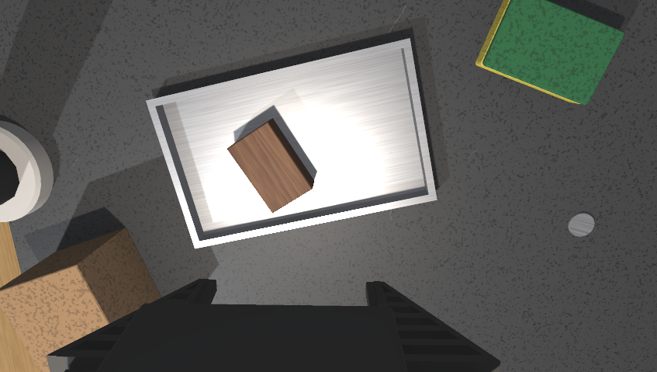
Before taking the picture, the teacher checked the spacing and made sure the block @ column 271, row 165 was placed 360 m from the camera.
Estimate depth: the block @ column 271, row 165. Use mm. Roughly 357 millimetres. The 360 m figure must have the wrong number or unit.
